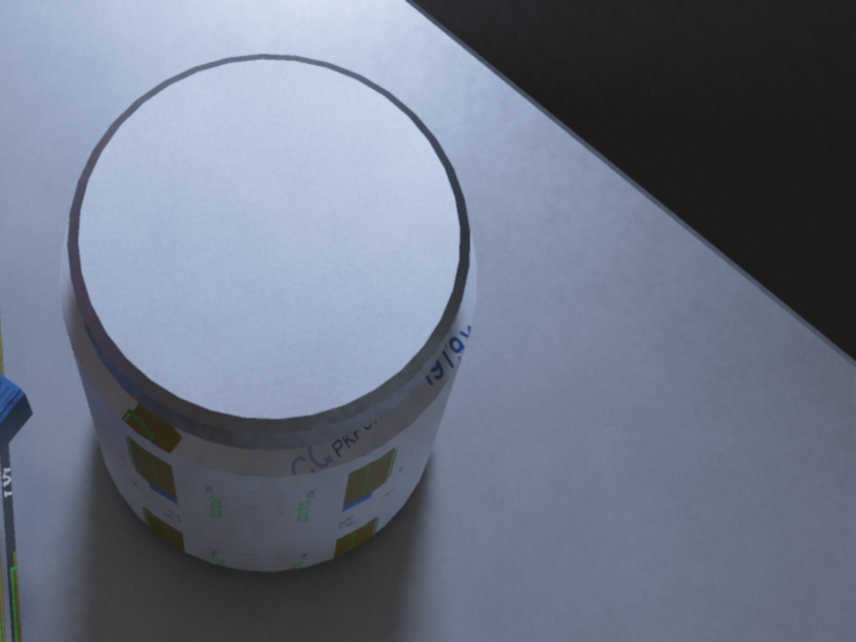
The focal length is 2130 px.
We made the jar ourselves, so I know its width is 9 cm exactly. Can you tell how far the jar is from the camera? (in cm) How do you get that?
Physical size = 9.0 cm (given)
Endpoints: (78, 365), (473, 252)
Apparent size = √((473 − 78)² + (365 − 252)²) = 411 px
Depth = focal length × physical size ÷ apparent size = 2130 × 9.0 ÷ 411 = 46.6 cm
